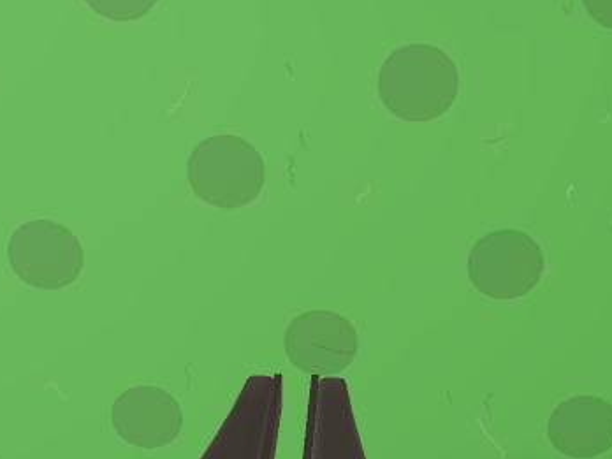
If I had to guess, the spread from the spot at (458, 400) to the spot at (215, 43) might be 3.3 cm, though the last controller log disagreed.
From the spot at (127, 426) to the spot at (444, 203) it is 7.5 cm.
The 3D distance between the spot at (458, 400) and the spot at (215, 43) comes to 8 cm.
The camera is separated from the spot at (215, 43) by 18.3 cm.
